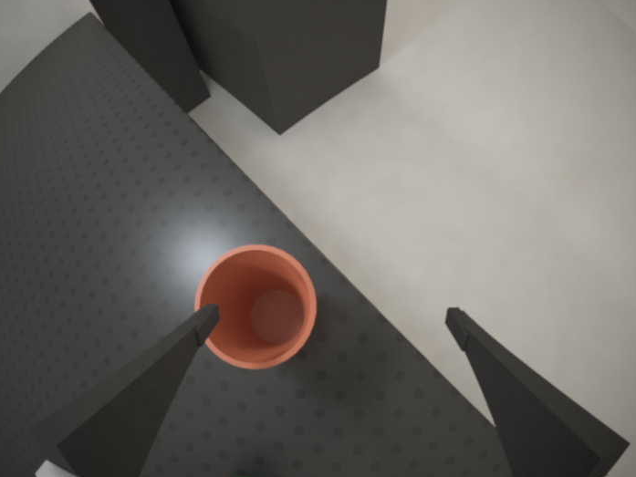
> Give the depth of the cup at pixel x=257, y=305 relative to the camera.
Roughly 22.8 centimeters.
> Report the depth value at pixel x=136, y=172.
Roughly 28 centimeters.
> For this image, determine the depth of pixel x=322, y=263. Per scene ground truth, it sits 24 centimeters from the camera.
24 centimeters.
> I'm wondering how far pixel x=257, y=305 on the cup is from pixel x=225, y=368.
Roughly 5.6 centimeters.
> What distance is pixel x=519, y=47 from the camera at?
Roughly 130.2 centimeters.
